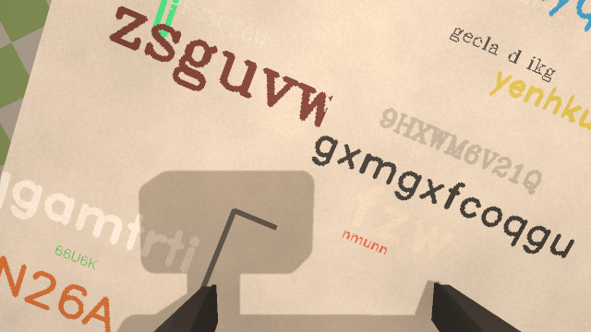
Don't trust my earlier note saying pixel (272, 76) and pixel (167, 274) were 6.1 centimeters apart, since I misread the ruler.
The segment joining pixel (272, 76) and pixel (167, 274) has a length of 7 centimeters.
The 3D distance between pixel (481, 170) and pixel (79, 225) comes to 12.3 centimeters.
